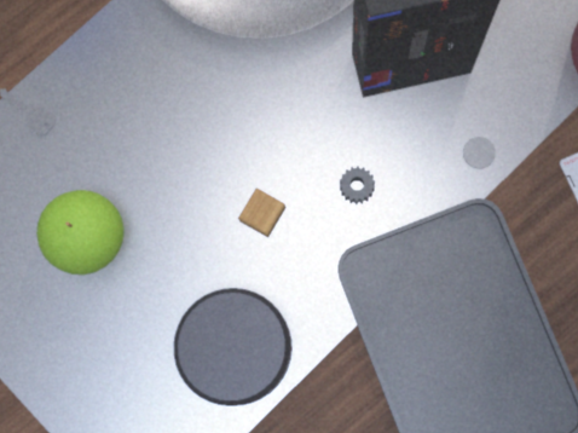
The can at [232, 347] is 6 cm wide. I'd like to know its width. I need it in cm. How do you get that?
True size = 6.0 cm (as stated)
Answer: 6.0 cm
